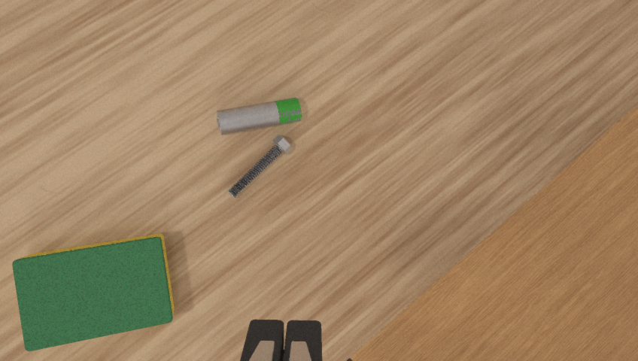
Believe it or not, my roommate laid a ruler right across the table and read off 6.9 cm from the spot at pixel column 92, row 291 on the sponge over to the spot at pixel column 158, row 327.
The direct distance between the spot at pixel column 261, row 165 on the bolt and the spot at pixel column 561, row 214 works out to 134.8 cm.
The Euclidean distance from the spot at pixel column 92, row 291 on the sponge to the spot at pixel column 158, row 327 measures 6.9 cm.
